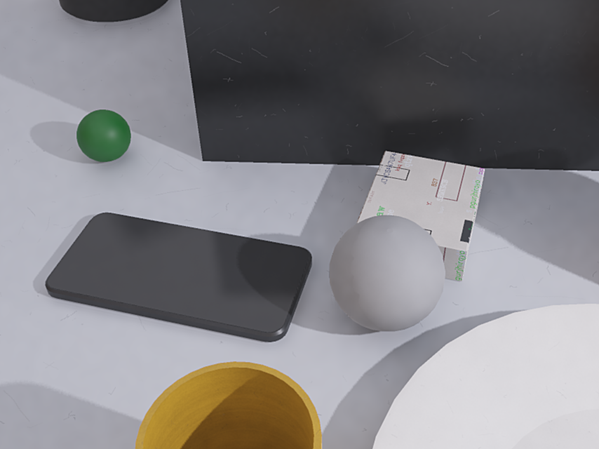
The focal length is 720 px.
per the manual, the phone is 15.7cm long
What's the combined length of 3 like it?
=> 47.1cm
